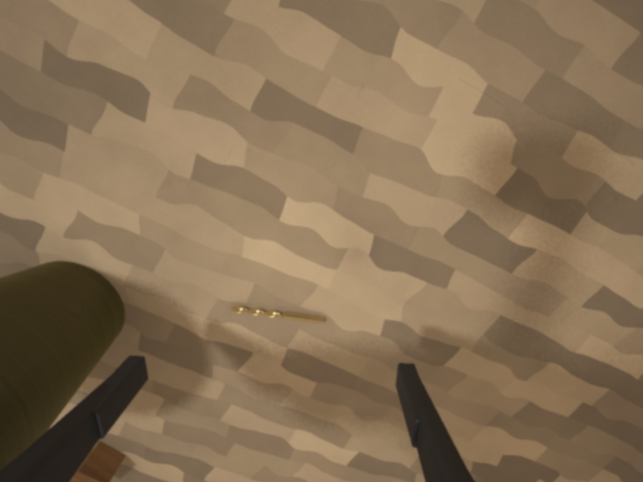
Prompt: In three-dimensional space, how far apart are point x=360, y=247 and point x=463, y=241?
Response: ~2.1 in

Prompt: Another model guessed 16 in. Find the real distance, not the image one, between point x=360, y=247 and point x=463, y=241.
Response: ~2.1 in

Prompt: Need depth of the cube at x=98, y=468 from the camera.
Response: ~7.8 in

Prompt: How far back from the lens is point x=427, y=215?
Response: ~6.1 in

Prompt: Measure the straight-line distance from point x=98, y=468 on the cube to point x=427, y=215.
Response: ~9.8 in

